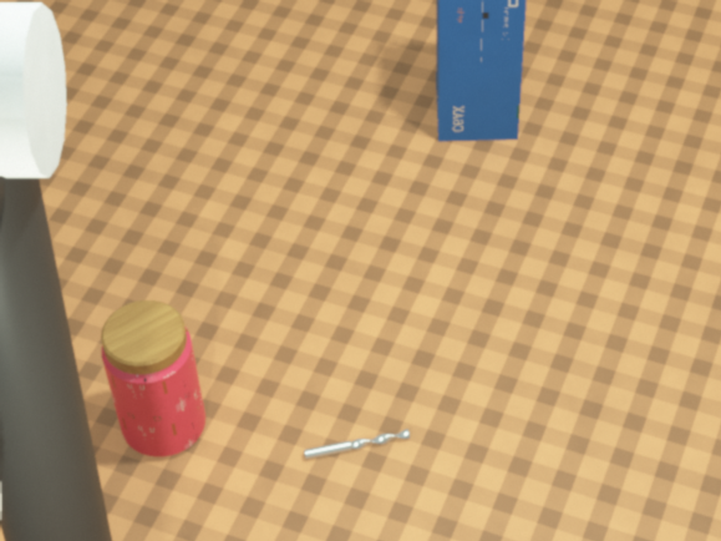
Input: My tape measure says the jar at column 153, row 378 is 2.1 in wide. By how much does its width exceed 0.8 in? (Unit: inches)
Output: 1.3
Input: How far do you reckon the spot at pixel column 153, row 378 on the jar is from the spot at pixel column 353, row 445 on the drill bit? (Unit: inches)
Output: 5.6
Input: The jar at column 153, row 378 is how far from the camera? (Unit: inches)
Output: 37.3
